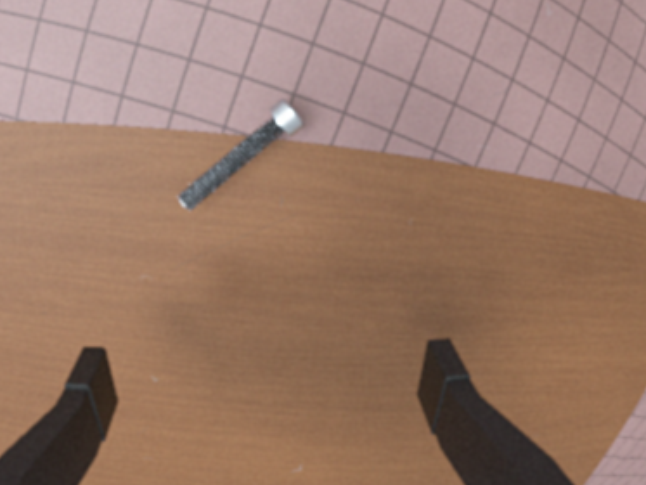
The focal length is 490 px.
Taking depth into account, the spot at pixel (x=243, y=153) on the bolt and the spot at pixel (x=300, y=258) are 5 cm apart.
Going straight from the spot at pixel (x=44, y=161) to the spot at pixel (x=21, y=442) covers 10.8 cm.
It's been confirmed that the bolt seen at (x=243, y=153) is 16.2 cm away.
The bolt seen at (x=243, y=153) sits 16.2 cm from the camera.
